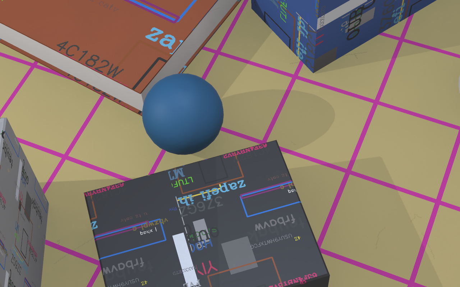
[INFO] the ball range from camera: 372 mm
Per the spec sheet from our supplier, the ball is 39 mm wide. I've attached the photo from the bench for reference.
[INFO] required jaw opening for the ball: 39 mm
